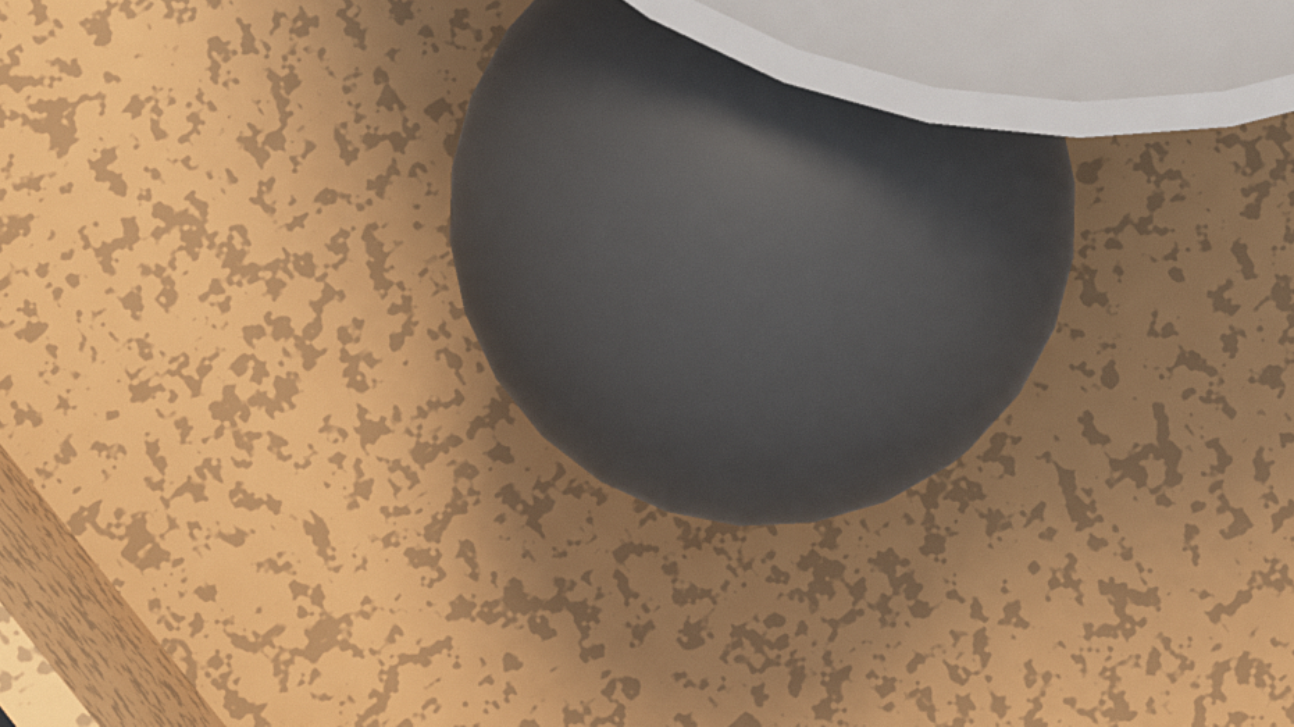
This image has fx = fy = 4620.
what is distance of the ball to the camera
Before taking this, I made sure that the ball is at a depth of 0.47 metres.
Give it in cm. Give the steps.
Depth: about 47.0 cm (your figure)
There's nothing to calculate: the depth is 47.0 cm.
